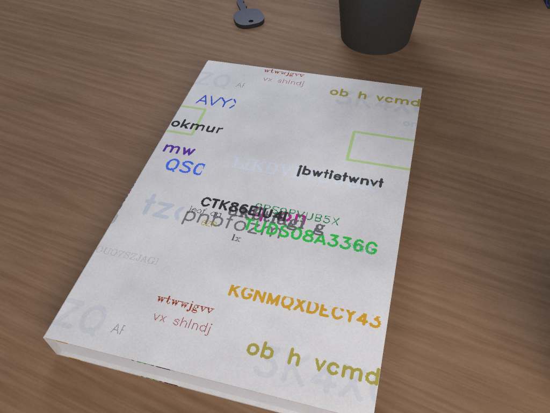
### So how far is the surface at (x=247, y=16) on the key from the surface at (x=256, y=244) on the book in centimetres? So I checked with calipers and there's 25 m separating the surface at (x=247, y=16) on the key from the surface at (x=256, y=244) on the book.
About 24.6 centimeters, going by the photo. Is 25 m a typo?

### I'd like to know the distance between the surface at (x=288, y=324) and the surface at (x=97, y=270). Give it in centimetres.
9.9 centimeters

